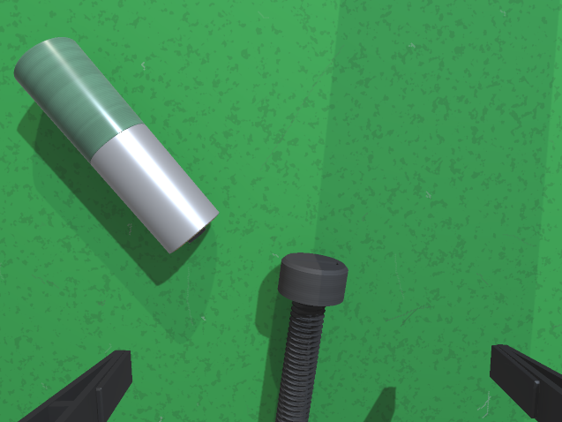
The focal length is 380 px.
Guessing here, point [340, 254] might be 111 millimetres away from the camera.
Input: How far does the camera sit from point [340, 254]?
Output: About 140 millimetres
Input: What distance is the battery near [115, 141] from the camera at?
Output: About 111 millimetres
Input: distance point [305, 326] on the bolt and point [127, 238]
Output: About 70 millimetres
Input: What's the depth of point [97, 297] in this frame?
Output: About 139 millimetres
